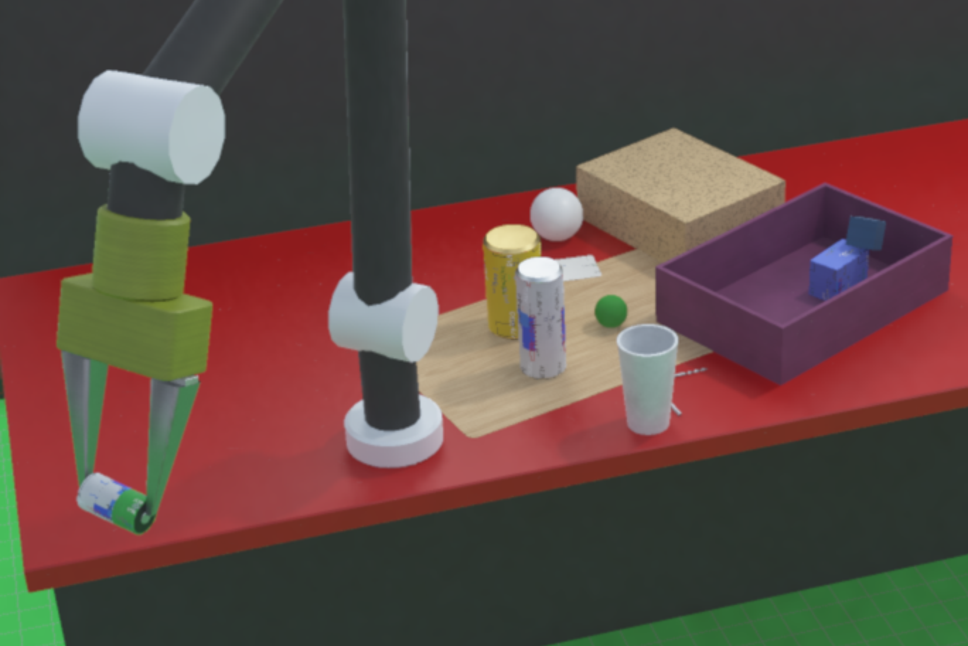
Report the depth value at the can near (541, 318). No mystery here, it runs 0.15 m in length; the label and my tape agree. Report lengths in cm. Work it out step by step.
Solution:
True size ≈ 15.0 cm (from the question)
Endpoints: (538, 258), (544, 378)
Size in the image = √((544 − 538)² + (378 − 258)²) = 120 px
Focal length ≈ 2000 px
Distance from the camera = focal length × true size / size in the image = 2000 × 15.0 / 120 = 250.0 cm
